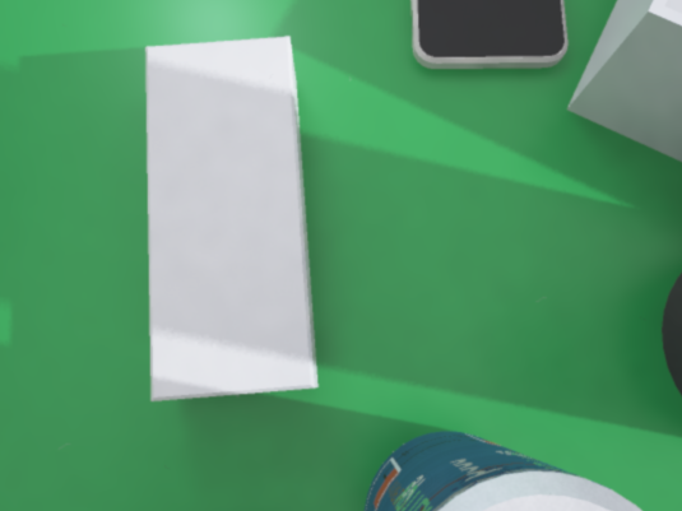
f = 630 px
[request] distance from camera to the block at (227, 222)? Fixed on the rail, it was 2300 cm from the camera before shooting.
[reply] That 2300 cm doesn't fit this picture. I'd estimate 22.7 cm.
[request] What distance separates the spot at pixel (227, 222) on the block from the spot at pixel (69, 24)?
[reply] ~13.8 cm.
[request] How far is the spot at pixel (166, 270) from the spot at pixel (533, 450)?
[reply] ~15.7 cm.
